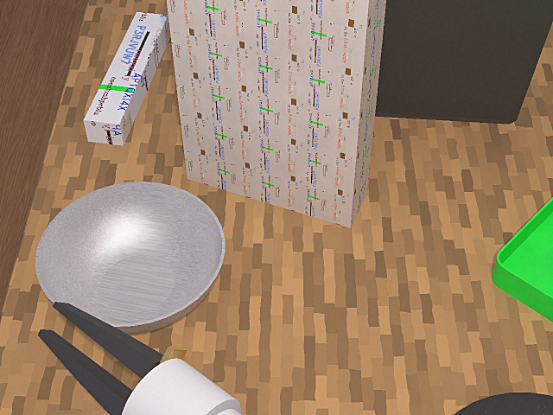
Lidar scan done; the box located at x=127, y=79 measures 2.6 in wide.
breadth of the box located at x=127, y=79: 2.6 in
